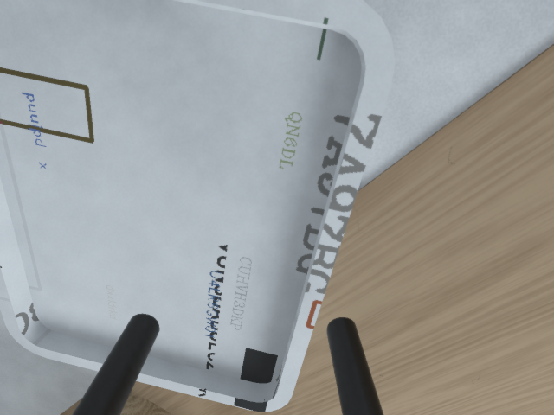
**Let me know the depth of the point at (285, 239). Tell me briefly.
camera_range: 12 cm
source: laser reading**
The camera depth at the point at (285, 239) is 12 cm.

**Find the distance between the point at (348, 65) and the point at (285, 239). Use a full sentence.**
The vector from the point at (348, 65) to the point at (285, 239) has a length of 6.6 cm.

